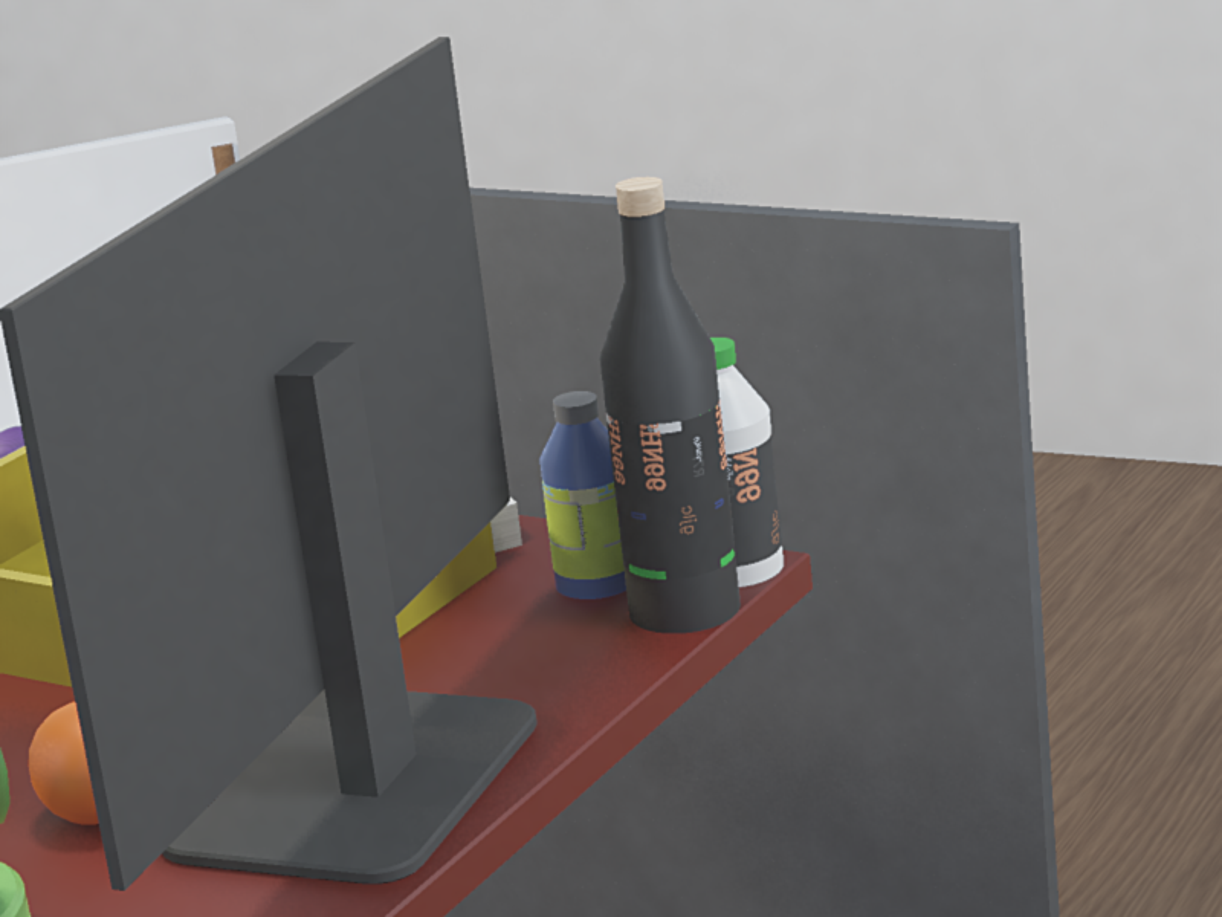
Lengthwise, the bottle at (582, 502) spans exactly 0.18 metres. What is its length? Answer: 0.18 metres
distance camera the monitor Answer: 2.05 metres
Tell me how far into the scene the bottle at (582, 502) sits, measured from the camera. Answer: 2.44 metres
